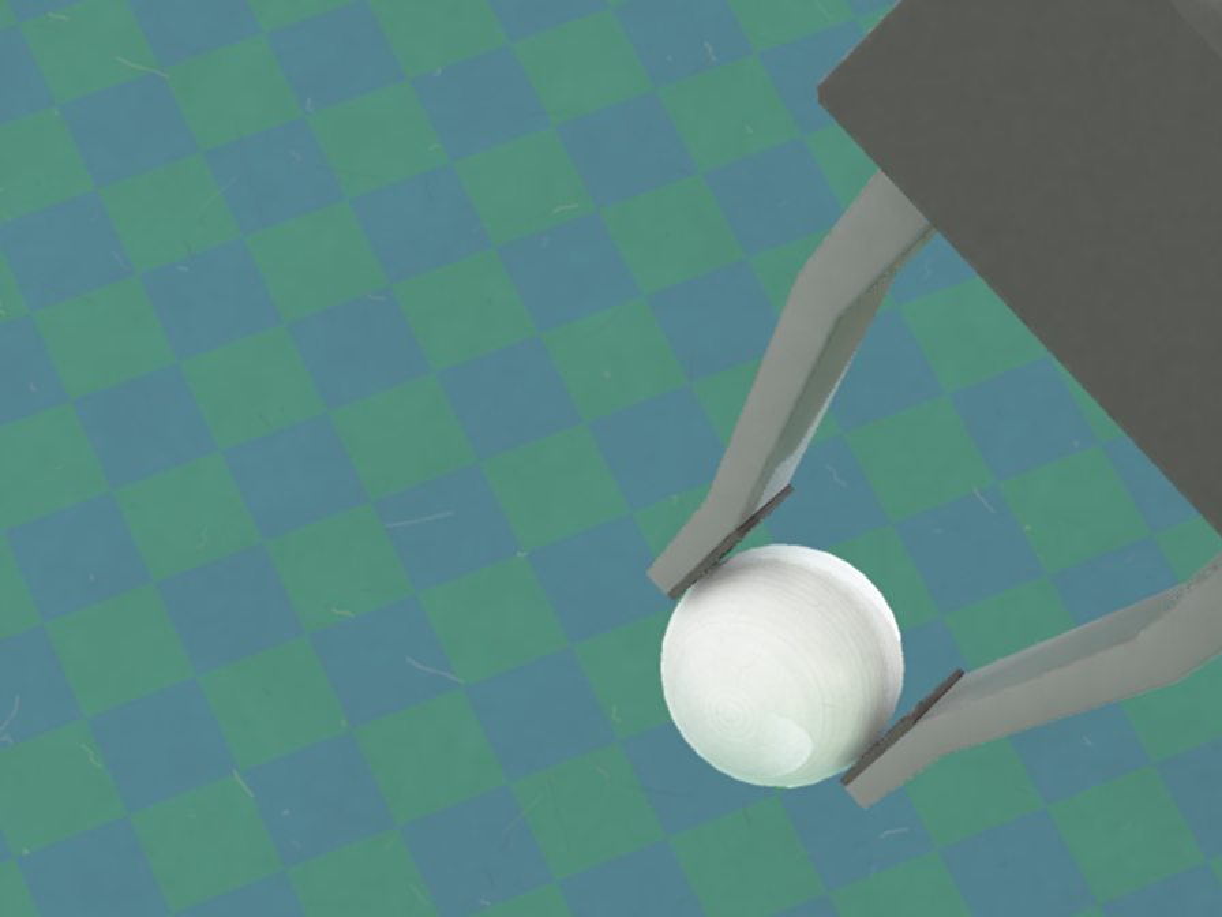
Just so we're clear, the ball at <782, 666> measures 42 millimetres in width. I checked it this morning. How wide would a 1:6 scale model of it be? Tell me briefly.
That would be 7 millimetres.

